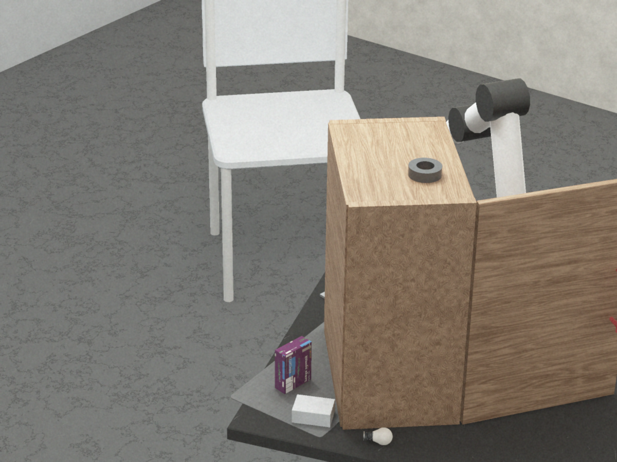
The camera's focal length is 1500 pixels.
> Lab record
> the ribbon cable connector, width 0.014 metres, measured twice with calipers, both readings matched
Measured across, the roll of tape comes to 0.06 metres.
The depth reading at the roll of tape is 2.6 metres.
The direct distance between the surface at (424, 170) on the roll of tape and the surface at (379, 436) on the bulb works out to 0.5 metres.
